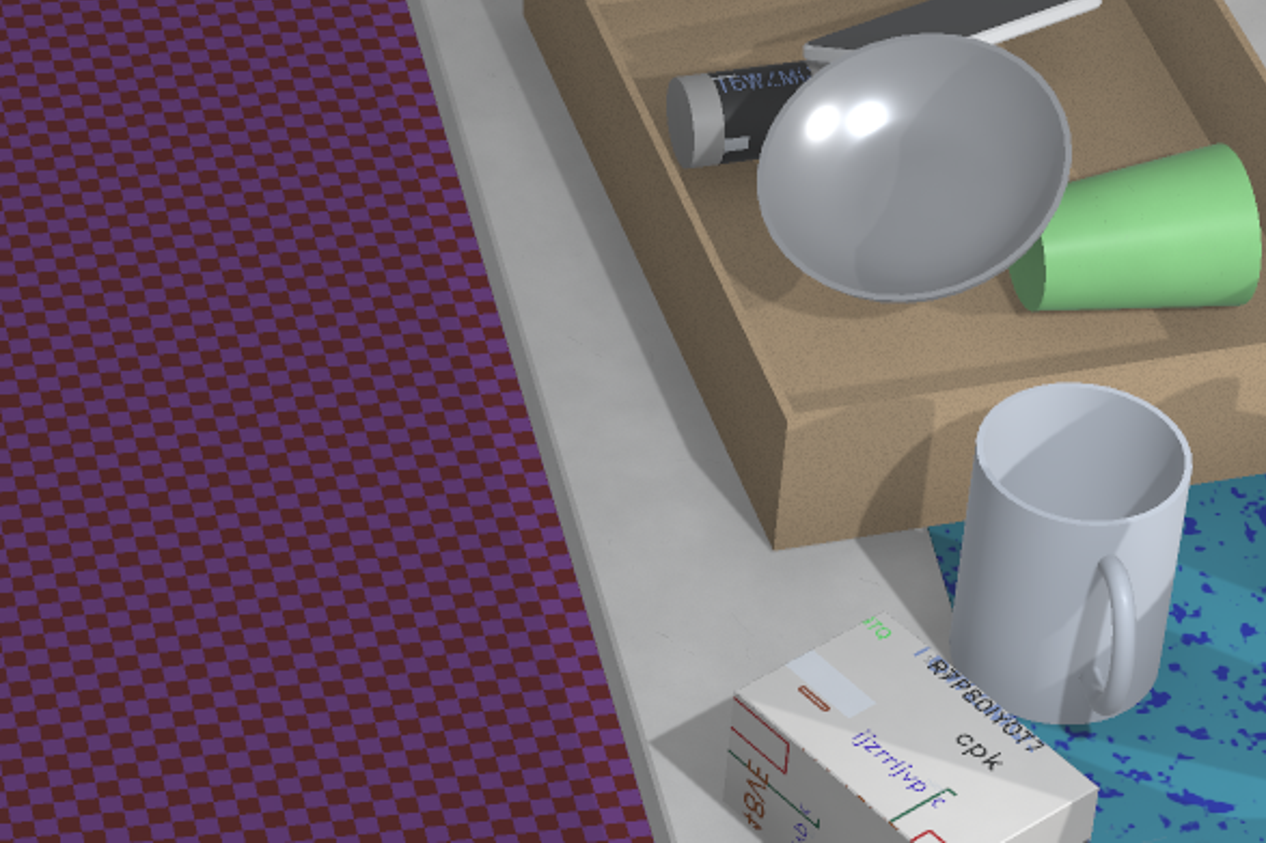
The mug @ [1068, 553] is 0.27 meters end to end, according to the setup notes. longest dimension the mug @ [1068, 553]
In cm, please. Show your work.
True size ≈ 27.0 cm (your figure)
No estimate is needed, so the answer is 27.0 cm.
